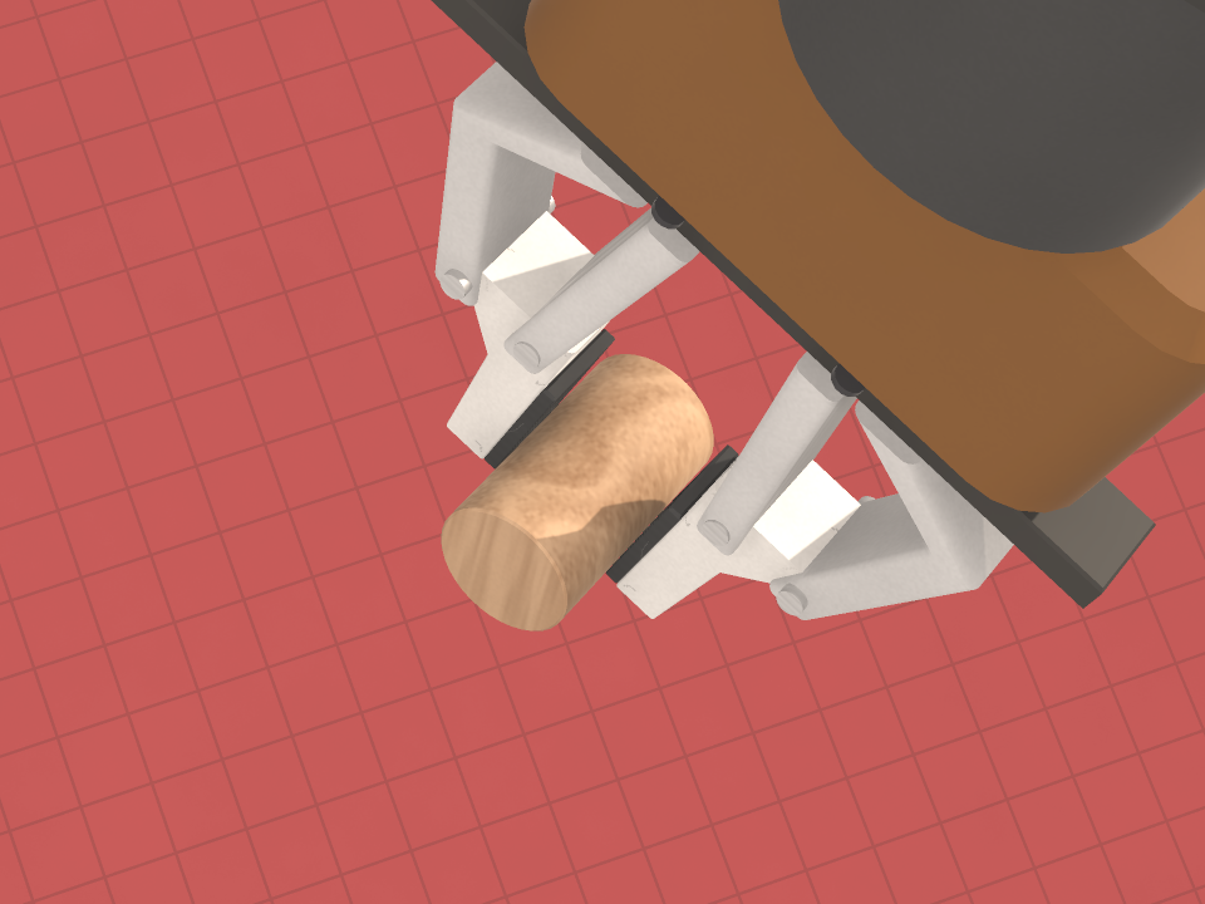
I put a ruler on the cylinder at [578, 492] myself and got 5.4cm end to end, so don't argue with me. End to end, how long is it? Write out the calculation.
Real span = 5.4 cm (as stated)
No estimate is needed, so the answer is 5.4 cm.
